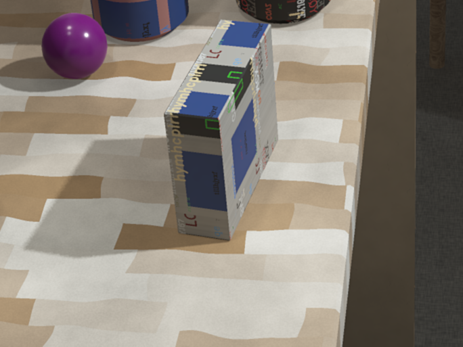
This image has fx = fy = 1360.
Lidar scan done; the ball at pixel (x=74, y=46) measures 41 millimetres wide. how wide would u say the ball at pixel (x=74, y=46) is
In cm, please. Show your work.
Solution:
Real span = 4.1 cm (given)
There's nothing to calculate: the width is 4.1 cm.
